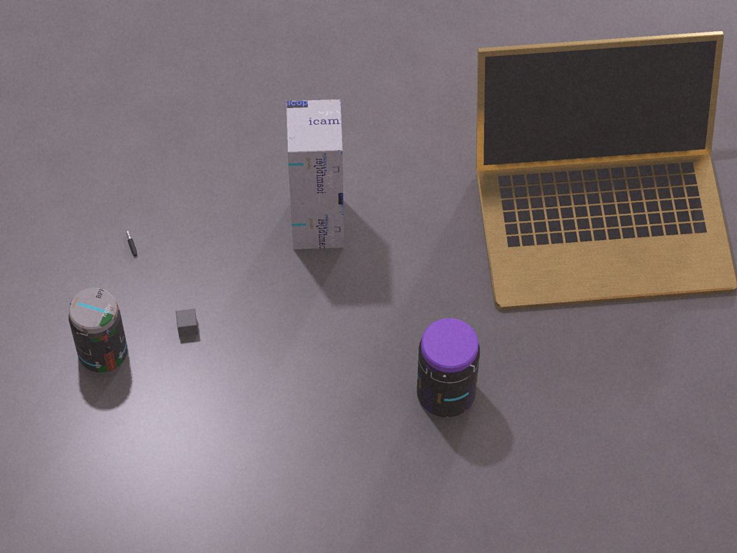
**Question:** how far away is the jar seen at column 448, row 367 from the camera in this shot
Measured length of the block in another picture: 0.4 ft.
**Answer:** 7.9 ft

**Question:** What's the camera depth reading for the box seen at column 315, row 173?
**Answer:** 8.2 ft

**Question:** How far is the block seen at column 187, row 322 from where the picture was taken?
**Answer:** 8.4 ft

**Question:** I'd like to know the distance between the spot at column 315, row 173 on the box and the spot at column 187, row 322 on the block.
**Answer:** 0.8 ft

